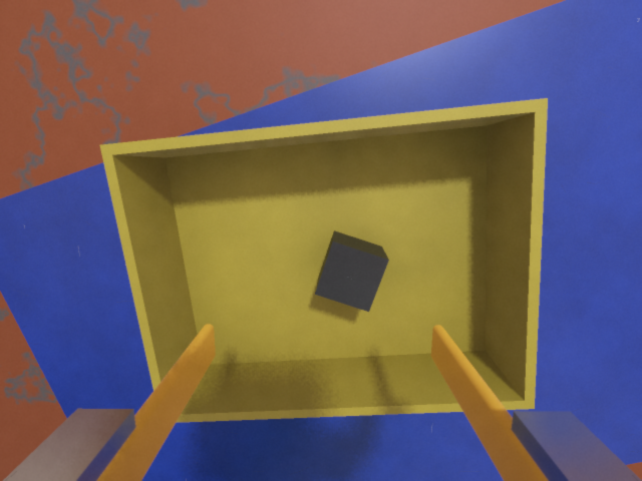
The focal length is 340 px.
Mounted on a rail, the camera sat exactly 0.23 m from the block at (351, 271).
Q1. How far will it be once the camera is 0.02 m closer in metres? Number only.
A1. 0.21

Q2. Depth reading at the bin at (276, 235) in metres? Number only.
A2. 0.27

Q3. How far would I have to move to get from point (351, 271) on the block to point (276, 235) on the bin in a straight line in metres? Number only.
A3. 0.07

